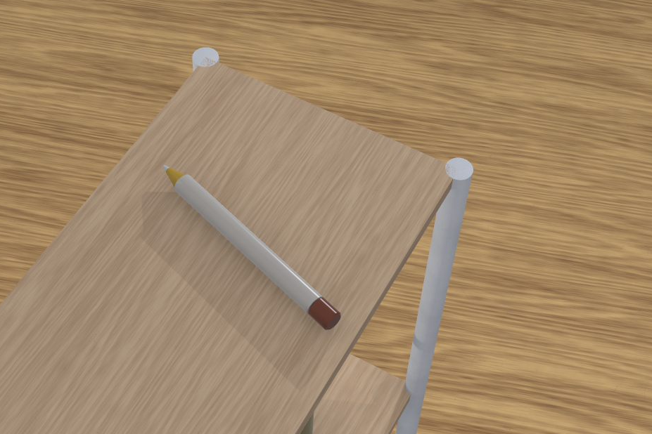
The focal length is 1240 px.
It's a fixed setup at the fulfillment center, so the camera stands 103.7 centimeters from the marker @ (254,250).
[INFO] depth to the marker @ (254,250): 103.7 centimeters
